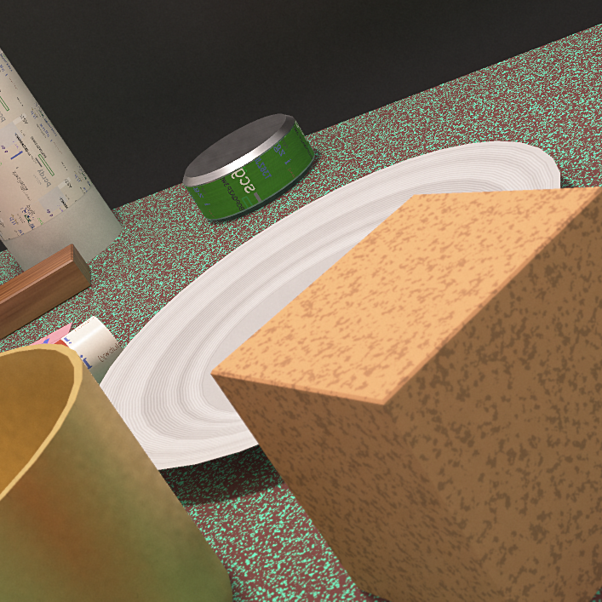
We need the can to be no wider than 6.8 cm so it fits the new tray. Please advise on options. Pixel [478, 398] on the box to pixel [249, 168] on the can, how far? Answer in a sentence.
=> The segment joining pixel [478, 398] on the box and pixel [249, 168] on the can has a length of 50.6 cm.
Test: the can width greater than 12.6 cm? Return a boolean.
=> False
